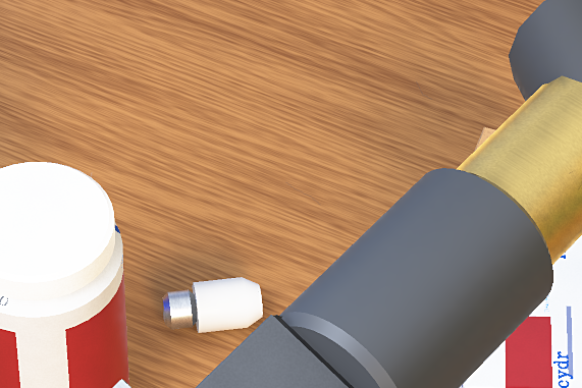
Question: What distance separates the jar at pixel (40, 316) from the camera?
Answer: 1.262 m

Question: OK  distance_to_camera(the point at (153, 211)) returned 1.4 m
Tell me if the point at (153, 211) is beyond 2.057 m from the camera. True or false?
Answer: false

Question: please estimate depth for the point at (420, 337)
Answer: 0.902 m

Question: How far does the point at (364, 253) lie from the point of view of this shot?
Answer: 0.918 m

